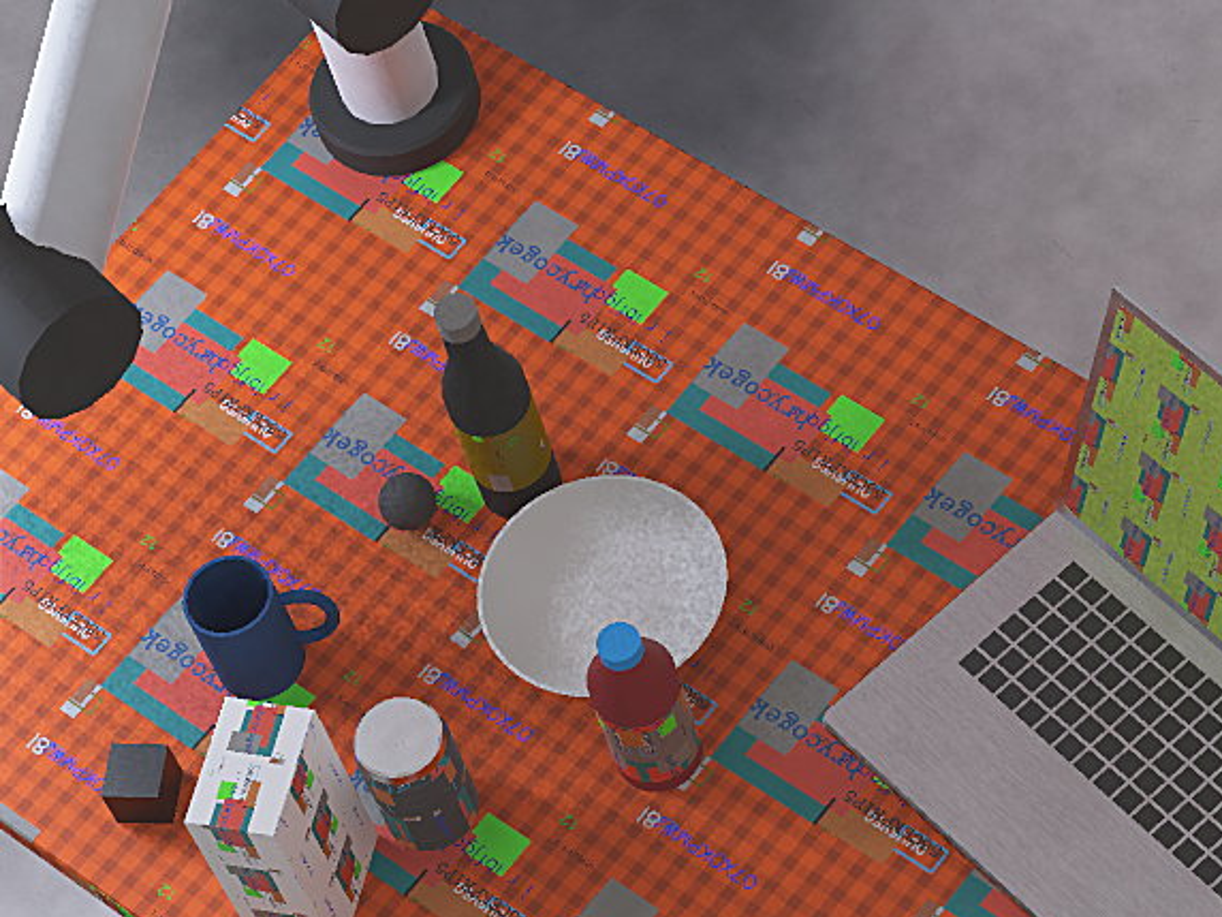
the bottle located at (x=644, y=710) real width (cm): 6
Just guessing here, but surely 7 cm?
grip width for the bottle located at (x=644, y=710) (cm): 6
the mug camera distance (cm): 294
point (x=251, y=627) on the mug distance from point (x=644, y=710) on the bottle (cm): 30
